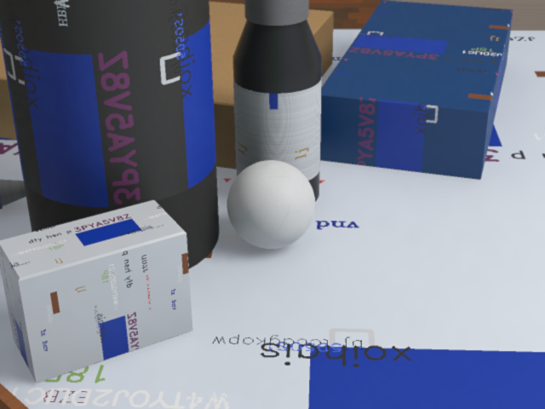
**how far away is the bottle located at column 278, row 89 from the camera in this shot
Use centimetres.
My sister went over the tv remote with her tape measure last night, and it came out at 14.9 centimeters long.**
42.3 centimeters

